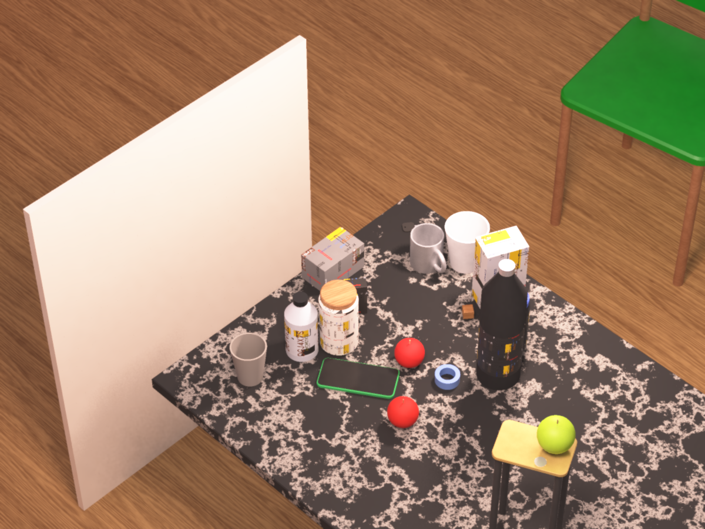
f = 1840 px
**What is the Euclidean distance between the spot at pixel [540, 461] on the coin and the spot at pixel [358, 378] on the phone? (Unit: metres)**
About 0.57 m apart.

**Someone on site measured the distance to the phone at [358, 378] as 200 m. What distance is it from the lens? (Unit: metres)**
Roughly 3.64 m. The 200 m figure must have the wrong number or unit.

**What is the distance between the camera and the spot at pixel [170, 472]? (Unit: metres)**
Its depth is about 4.43 m.

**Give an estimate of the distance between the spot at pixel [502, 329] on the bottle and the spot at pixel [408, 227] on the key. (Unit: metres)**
They're about 0.51 m apart.

